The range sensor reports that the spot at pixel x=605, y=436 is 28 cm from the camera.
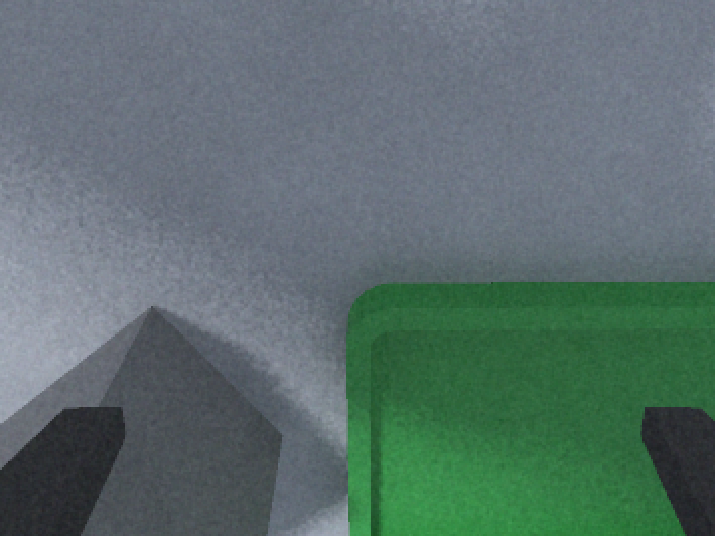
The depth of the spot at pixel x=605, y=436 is 28 cm.
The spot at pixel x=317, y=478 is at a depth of 29.2 cm.
